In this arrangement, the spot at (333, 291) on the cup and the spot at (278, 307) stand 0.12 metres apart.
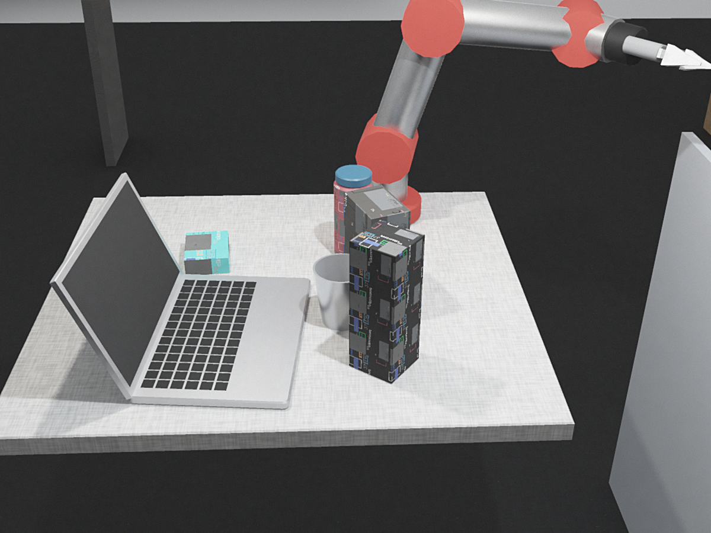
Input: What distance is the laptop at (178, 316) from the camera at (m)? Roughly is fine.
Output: approximately 1.32 metres
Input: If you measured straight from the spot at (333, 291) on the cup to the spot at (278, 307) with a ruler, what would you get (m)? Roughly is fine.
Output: 0.12 metres
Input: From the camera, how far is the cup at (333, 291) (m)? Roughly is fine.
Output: approximately 1.27 metres
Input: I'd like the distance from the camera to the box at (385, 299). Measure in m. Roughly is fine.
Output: approximately 1.14 metres
